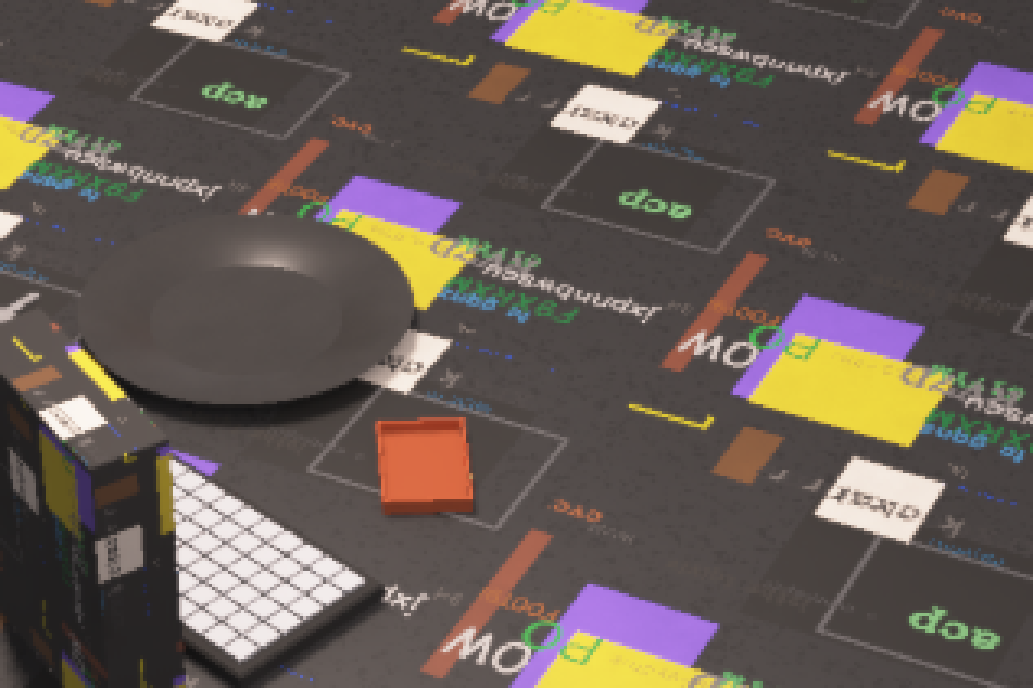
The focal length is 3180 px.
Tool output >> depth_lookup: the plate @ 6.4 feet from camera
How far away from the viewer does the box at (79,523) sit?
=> roughly 5.2 feet
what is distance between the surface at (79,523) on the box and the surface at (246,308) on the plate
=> roughly 1.3 feet
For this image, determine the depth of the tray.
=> roughly 6 feet
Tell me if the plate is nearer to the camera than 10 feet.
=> yes
